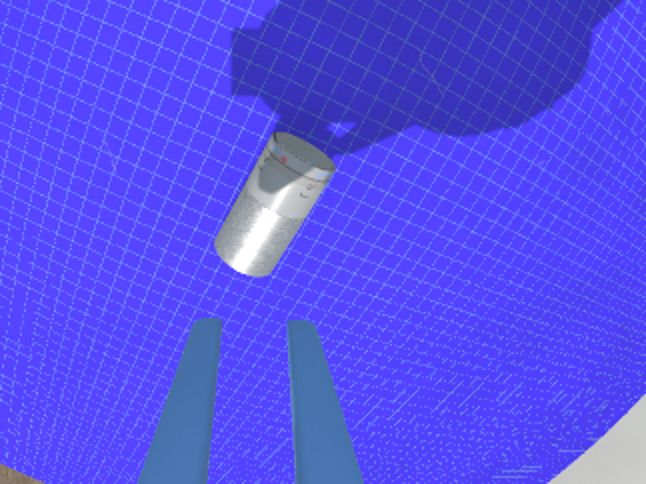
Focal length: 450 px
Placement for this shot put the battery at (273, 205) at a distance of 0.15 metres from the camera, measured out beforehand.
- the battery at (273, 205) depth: 0.15 metres
